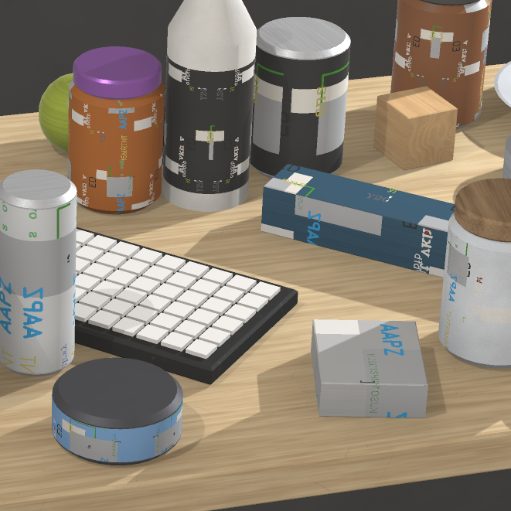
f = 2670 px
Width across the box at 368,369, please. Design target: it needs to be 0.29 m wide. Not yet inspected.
0.07 m

